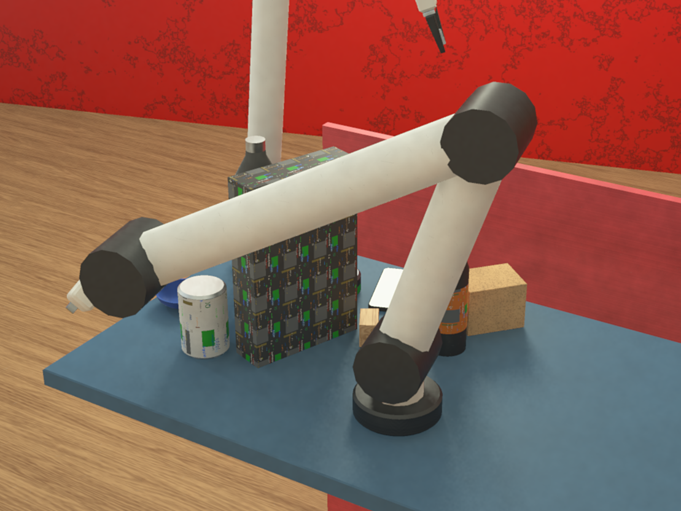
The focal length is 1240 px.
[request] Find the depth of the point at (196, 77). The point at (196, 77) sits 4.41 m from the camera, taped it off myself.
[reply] 4.41 m
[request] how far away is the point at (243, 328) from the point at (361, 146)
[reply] 0.54 m
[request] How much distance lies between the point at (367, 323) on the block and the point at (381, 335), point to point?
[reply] 0.19 m
